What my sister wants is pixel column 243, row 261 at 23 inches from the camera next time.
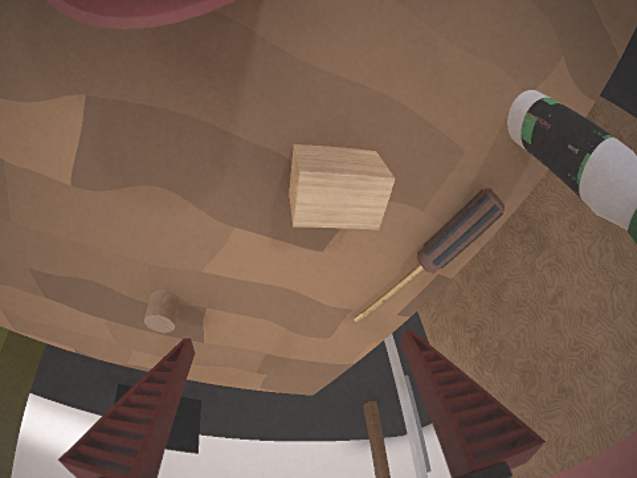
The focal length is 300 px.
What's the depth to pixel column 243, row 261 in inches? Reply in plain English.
8.6 inches or so.
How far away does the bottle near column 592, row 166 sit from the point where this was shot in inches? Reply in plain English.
Roughly 4.1 inches from the viewpoint.
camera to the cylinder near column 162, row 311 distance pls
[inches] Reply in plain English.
Close to 8.3 inches.
